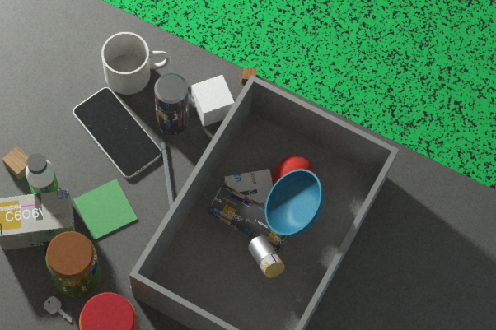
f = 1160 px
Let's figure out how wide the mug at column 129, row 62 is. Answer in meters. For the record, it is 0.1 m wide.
0.1
